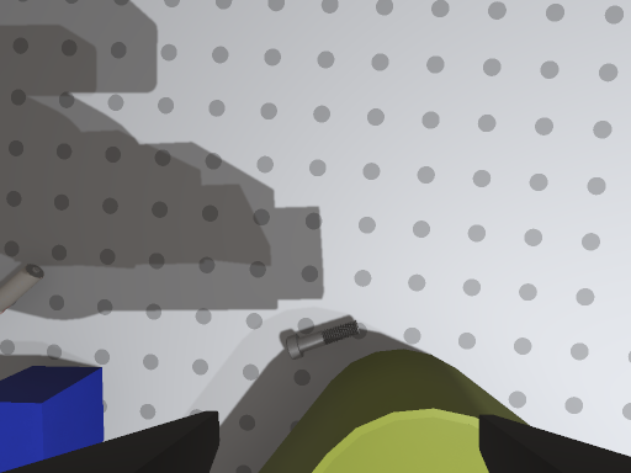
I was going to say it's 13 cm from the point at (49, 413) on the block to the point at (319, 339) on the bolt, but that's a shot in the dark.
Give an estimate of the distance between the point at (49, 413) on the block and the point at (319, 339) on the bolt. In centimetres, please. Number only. 13.1
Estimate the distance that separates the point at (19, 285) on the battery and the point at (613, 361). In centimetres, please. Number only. 31.8
